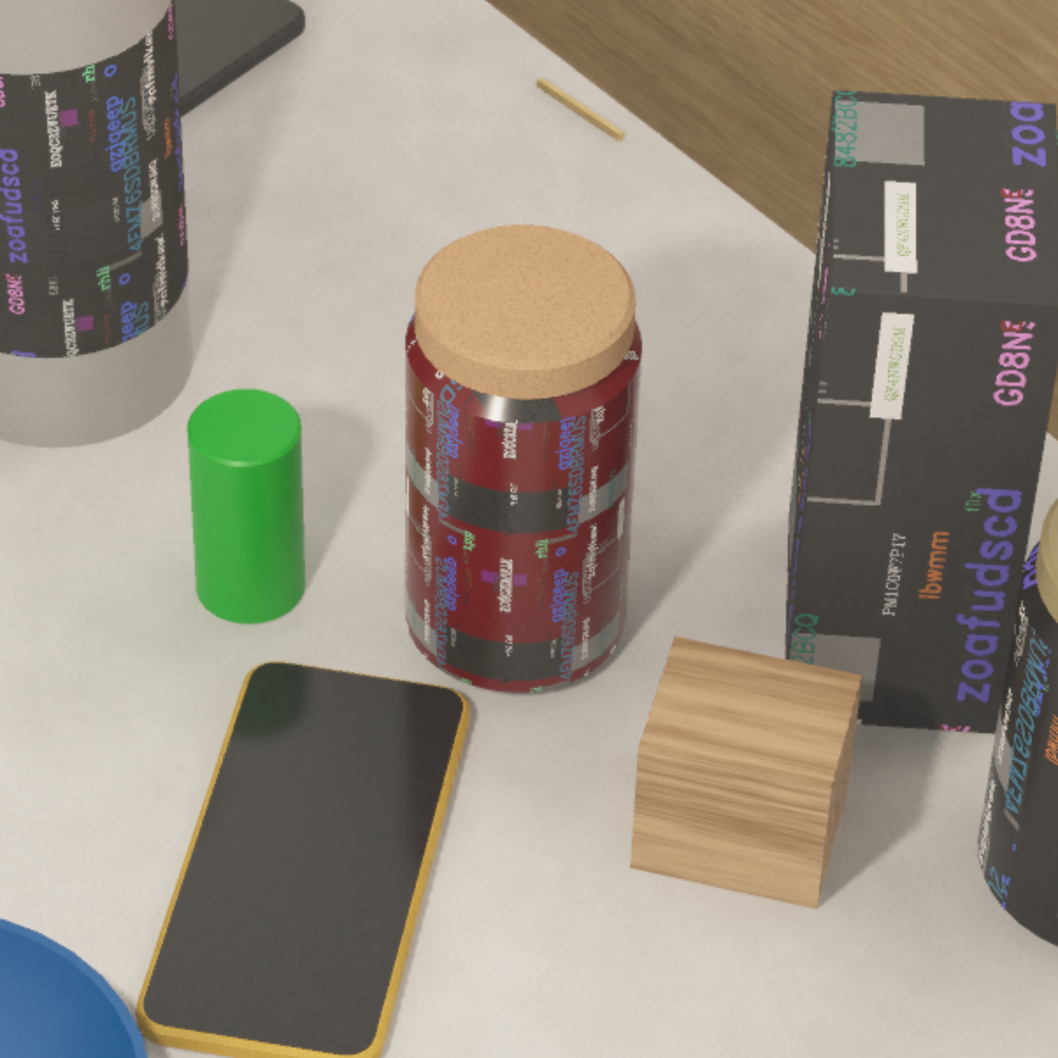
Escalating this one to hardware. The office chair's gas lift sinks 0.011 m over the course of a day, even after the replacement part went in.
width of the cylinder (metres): 0.034
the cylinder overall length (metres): 0.077
